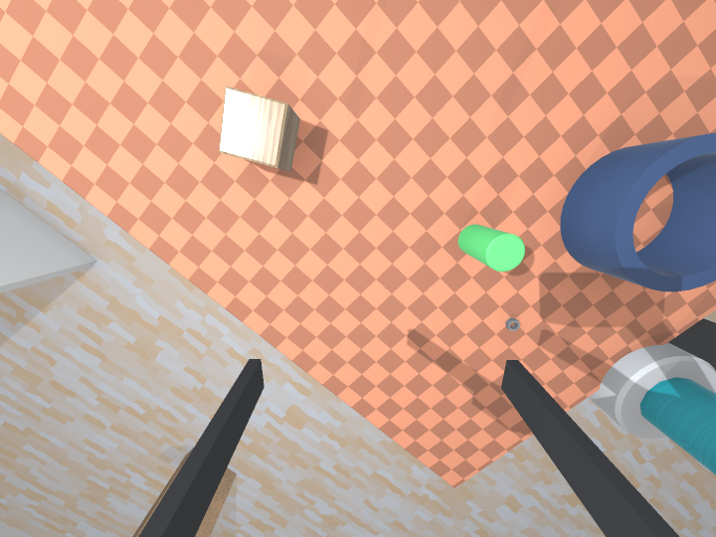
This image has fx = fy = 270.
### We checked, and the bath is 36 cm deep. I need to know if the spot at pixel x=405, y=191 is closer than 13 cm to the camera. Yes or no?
no

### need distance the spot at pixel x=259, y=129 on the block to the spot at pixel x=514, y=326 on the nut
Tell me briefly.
About 25.3 cm apart.

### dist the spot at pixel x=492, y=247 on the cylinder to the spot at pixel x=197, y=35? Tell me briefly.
Around 24 cm.

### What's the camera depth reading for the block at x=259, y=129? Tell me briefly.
16.2 cm from the camera.

